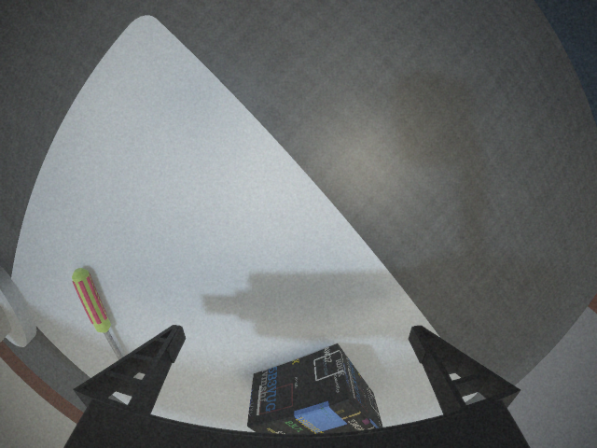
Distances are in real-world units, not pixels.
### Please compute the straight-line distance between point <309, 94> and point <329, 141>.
About 2.2 cm

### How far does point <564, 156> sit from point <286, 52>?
About 18.9 cm

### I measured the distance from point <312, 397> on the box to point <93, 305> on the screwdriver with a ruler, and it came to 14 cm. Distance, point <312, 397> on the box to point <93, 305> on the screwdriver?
14 cm

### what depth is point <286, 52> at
About 9.5 cm

